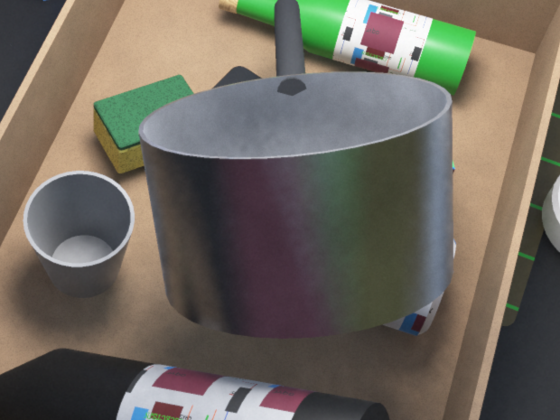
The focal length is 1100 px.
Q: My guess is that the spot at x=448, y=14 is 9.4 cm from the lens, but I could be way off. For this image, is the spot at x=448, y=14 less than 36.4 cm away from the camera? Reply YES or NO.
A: NO
